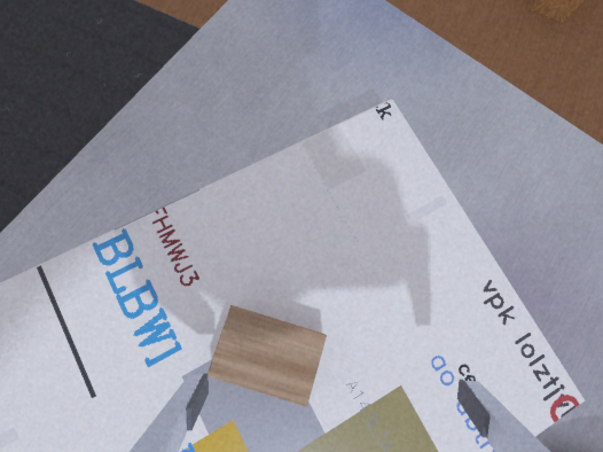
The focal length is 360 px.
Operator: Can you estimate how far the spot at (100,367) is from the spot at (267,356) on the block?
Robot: 6.8 centimetres.
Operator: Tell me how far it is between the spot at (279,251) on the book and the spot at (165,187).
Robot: 7.9 centimetres.
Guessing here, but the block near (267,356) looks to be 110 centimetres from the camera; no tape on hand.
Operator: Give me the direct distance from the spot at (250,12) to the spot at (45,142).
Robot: 14 centimetres.
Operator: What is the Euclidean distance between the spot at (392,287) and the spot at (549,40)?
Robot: 142.8 centimetres.
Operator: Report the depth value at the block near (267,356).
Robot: 13.3 centimetres.
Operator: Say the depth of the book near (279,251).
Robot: 15.7 centimetres.
